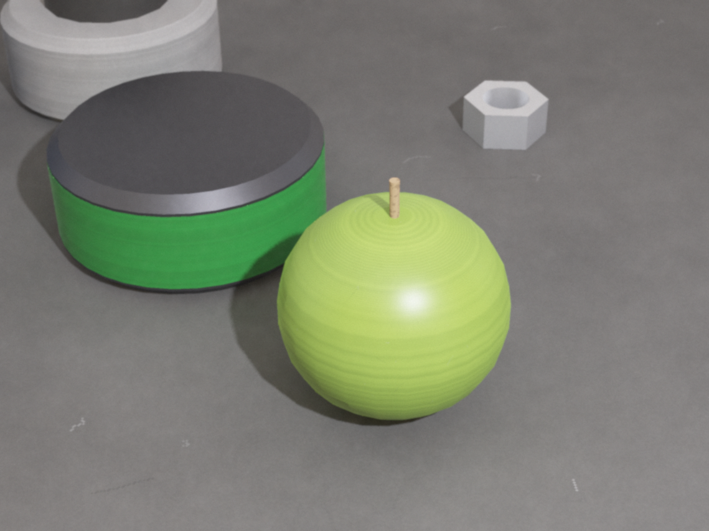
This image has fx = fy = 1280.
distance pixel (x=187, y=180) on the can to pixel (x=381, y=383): 9.7 centimeters
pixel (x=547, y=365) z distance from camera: 35.2 centimeters
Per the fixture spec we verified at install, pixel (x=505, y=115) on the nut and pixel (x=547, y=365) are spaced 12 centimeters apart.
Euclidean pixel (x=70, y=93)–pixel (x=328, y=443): 19.3 centimeters
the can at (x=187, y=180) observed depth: 37.1 centimeters
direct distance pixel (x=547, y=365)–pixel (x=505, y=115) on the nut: 12 centimeters
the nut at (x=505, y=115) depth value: 44.5 centimeters
